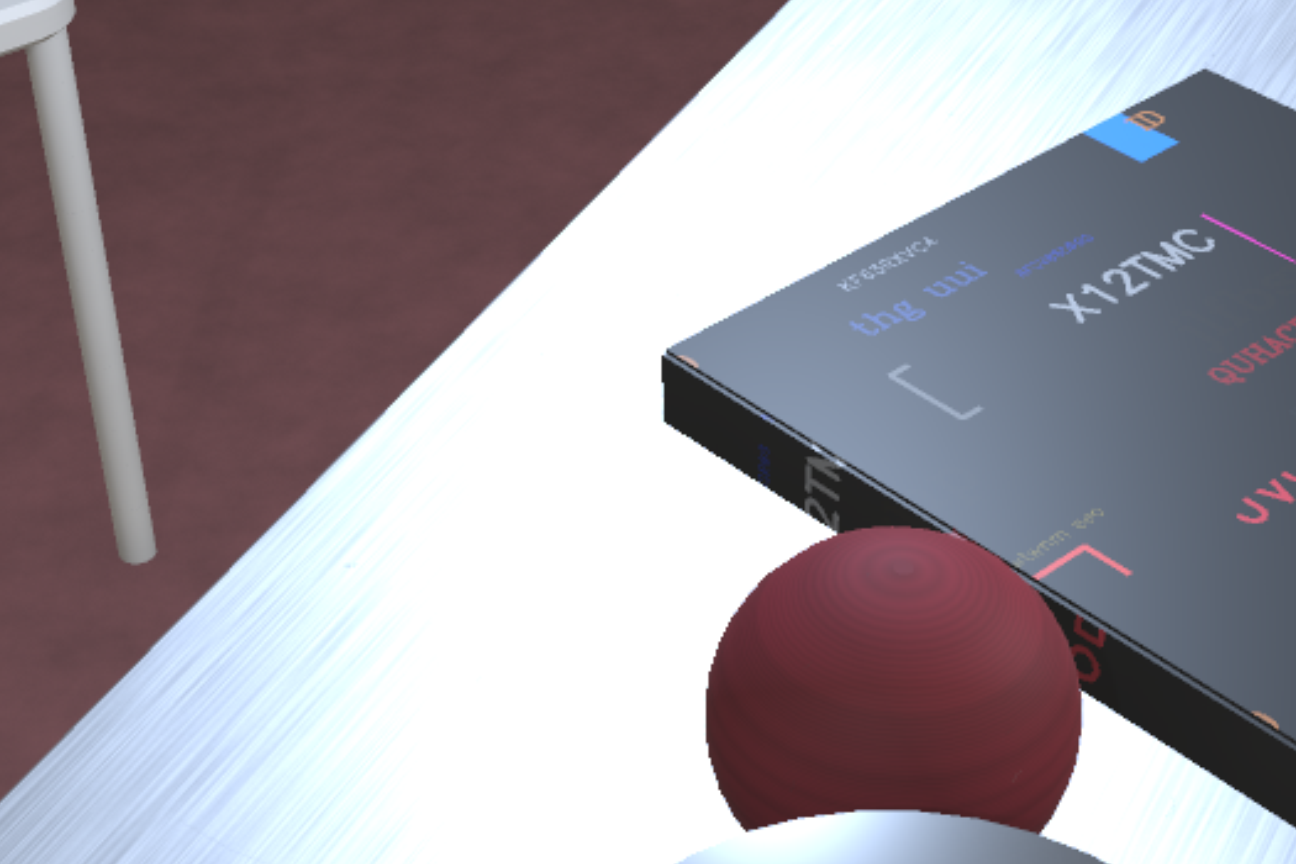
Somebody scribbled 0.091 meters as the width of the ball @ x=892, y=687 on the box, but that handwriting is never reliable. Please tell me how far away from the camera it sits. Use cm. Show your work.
True size ≈ 5.7 cm
Endpoints: (709, 677), (1077, 680)
Apparent size = √((1077 - 709)² + (680 - 677)²) = 368 px
Focal length ≈ 2640 px
Depth = focal length × true size / apparent size = 2640 × 5.7 / 368 = 40.9 cm
